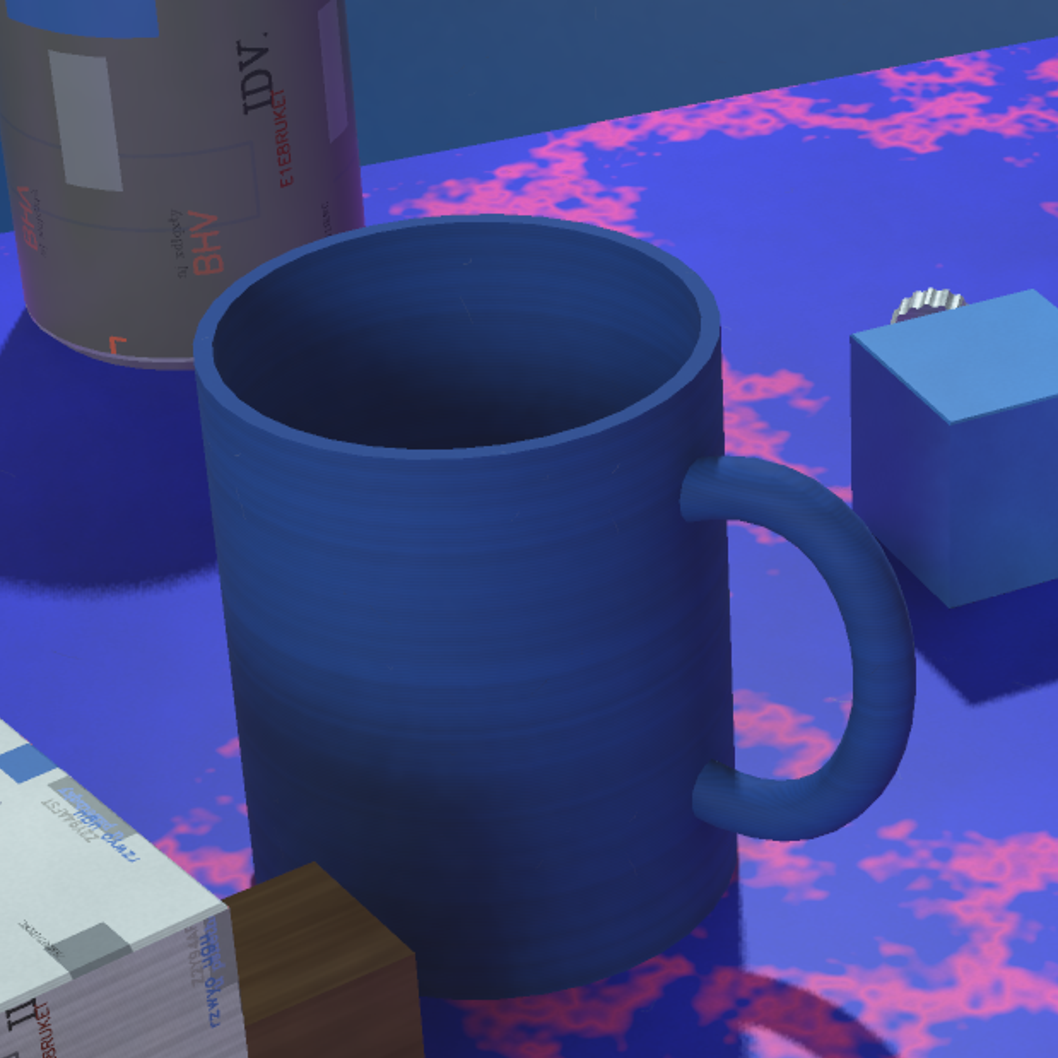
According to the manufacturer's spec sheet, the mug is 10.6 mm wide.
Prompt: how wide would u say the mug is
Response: 10.6 mm can't be right. It looks like about 10.6cm.

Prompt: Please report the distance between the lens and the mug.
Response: about 57.3cm

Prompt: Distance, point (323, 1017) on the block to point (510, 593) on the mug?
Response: about 6.9cm

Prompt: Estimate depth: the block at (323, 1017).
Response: about 56.9cm

